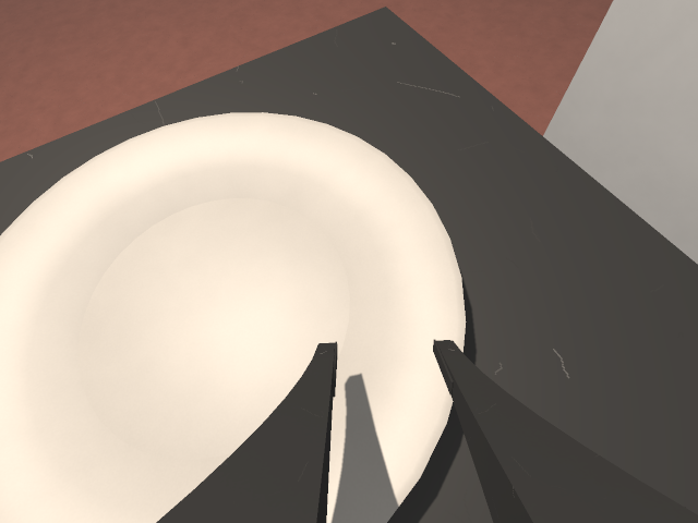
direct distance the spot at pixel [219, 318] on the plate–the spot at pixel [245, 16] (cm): 176.8
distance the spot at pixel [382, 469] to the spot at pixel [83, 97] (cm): 171.9
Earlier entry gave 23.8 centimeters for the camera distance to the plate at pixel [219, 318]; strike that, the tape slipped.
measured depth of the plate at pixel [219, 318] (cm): 16
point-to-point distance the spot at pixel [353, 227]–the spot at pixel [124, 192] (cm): 11.8
